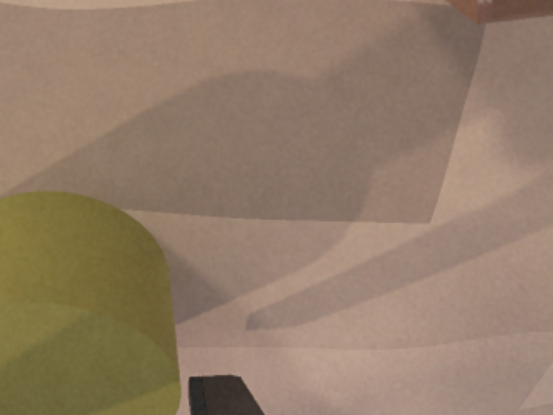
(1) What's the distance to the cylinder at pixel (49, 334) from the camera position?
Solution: 7.5 centimeters from the camera.
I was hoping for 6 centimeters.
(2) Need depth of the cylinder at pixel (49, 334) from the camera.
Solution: About 7.5 centimeters from the camera.
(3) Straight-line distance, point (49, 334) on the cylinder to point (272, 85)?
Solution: I get 4.5 centimeters.
